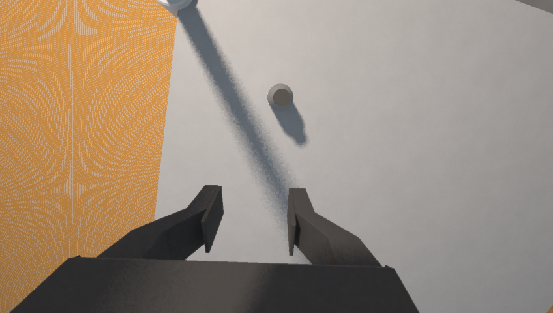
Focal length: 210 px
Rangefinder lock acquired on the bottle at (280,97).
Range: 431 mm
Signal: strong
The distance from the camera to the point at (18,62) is 1305 mm.
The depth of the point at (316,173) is 629 mm.
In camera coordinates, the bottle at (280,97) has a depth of 431 mm.
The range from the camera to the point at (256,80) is 550 mm.
